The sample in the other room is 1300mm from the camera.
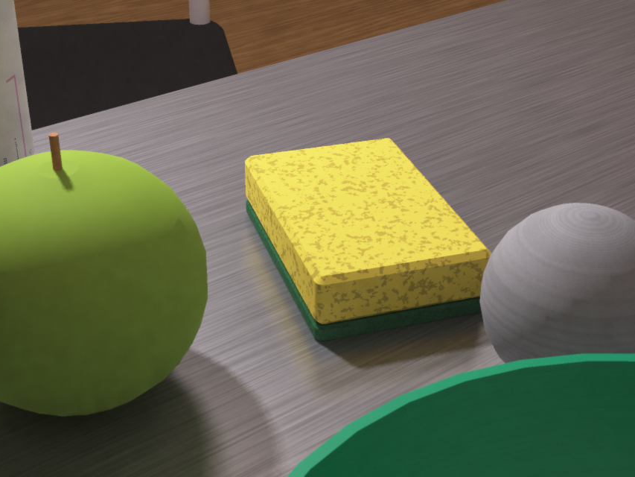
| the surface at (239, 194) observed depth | 436mm. |
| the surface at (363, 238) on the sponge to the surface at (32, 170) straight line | 114mm. |
